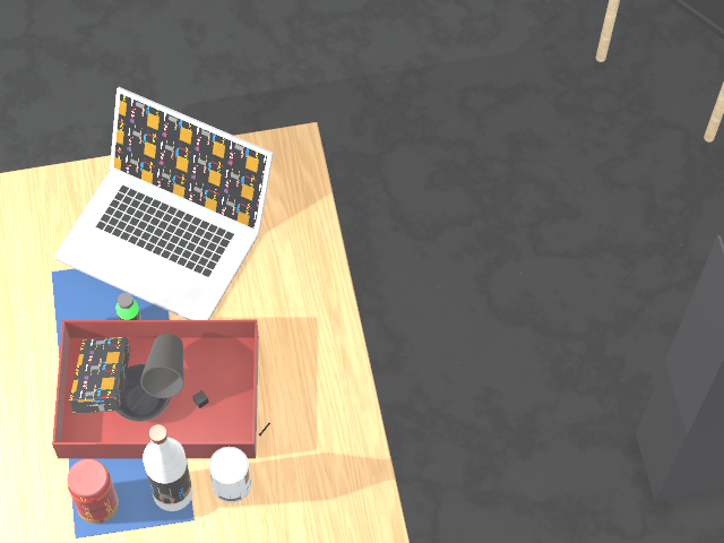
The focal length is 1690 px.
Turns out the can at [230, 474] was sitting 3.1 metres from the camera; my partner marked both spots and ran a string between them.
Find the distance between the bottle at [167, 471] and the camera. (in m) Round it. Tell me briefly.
The depth is 3 metres.
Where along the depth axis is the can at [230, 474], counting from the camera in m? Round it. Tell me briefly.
3.1 metres, as you mentioned.
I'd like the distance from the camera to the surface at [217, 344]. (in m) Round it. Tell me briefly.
That's 3.3 metres.
